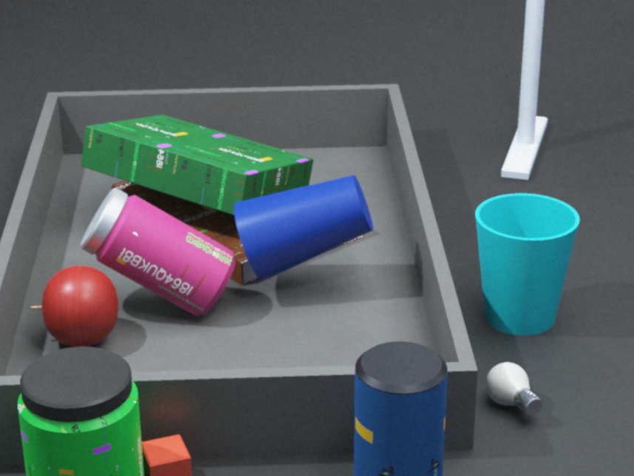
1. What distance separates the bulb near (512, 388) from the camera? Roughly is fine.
115 cm
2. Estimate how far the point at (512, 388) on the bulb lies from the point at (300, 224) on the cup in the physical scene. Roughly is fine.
25 cm
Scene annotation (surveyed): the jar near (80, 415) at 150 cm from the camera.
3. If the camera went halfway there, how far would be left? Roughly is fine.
75 cm
